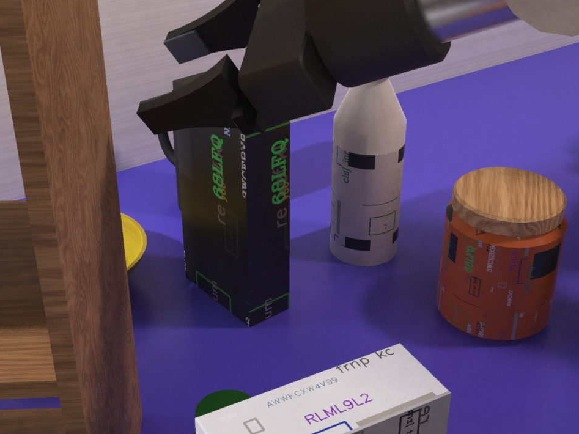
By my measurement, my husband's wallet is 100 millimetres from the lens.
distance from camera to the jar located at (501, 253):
614 millimetres
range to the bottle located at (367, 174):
700 millimetres
